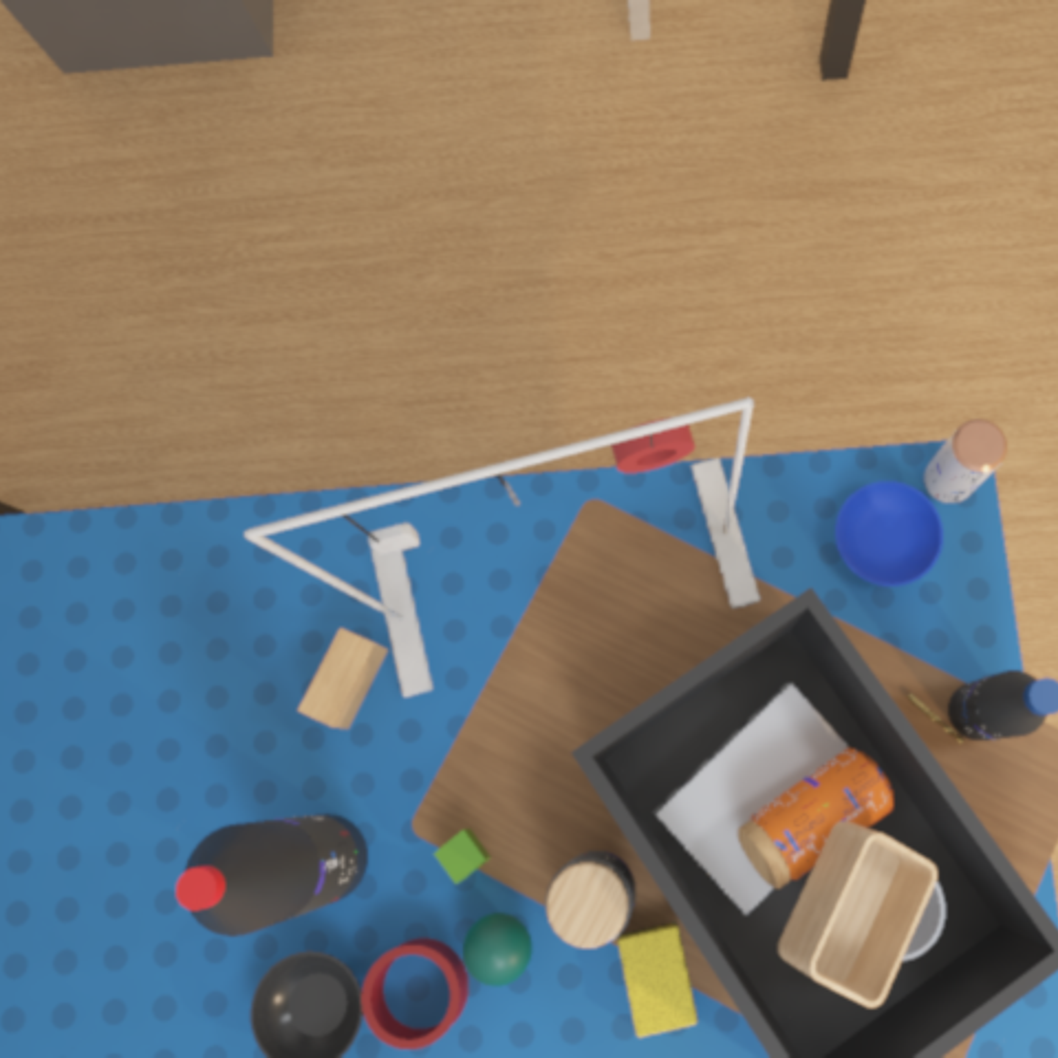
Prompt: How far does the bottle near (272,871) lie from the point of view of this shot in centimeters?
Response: ~90.2 centimetres.

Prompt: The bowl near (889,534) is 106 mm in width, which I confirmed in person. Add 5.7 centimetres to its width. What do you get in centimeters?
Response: 16.3 centimetres.

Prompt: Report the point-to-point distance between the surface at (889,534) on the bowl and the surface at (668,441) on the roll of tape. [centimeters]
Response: ~43.4 centimetres.

